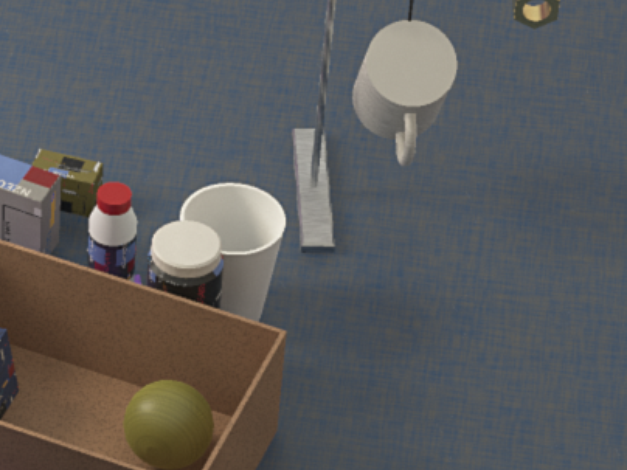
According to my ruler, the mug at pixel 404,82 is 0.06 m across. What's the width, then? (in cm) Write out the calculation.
True span ~ 6.0 cm (as stated)
Answer: 6.0 cm
